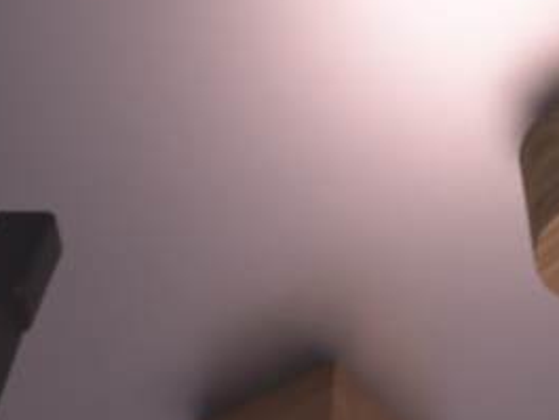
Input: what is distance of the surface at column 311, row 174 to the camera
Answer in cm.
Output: Close to 21.2 centimeters.
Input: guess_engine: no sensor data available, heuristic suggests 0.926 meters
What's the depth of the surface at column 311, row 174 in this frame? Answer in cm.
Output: Roughly 21.2 centimeters.
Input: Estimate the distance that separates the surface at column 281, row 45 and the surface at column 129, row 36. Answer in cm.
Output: Around 2.8 centimeters.
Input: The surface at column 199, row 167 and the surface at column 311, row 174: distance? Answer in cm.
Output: 2.2 centimeters or so.
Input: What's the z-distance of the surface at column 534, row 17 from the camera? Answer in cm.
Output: About 18.5 centimeters from the camera.
